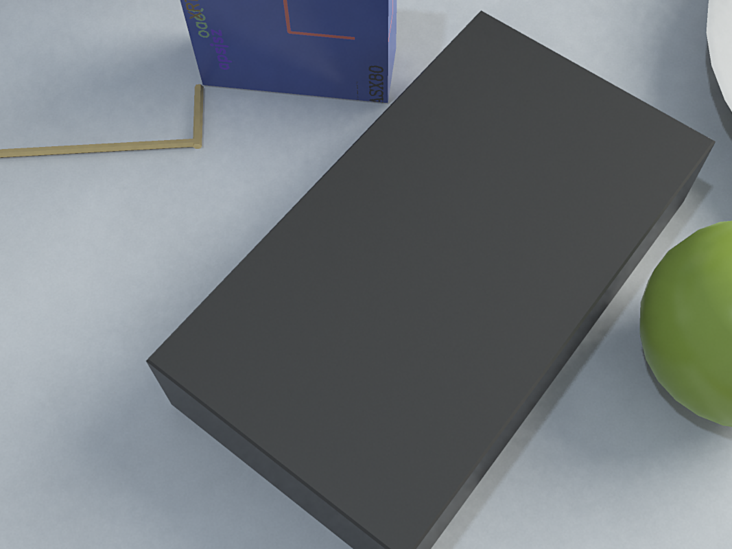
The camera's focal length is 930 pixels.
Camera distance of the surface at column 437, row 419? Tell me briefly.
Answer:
Roughly 26.5 cm from the viewpoint.
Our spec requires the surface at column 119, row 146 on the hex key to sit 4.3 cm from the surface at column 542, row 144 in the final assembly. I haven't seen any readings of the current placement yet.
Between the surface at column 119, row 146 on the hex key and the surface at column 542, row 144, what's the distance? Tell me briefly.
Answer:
That's roughly 15.9 cm.
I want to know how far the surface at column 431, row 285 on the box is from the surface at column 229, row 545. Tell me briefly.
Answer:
Just about 10.1 cm.
